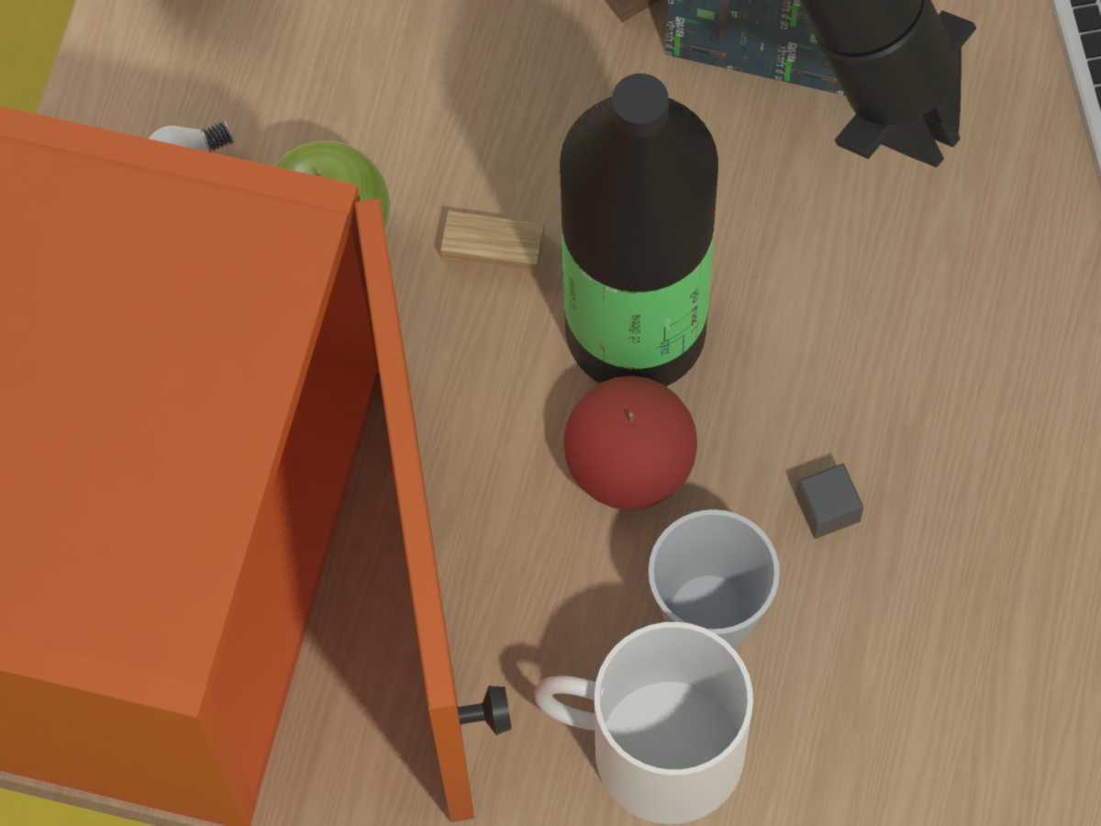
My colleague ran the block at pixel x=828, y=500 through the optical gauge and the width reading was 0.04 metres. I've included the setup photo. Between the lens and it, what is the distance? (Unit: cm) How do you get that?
Actual size ≈ 4.0 cm (your figure)
Endpoints: (801, 511), (856, 490)
Size in the image = √((856 - 801)² + (511 - 490)²) = 59 px
Focal length ≈ 3110 px
Distance from the camera = focal length · actual size / size in the image = 3110 · 4.0 / 59 = 210.8 cm
